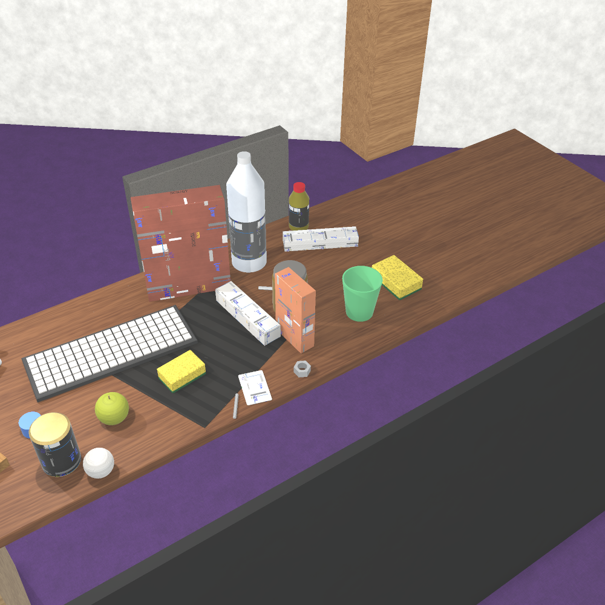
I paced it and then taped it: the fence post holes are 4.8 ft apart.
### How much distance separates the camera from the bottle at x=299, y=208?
Maybe 6.2 ft.

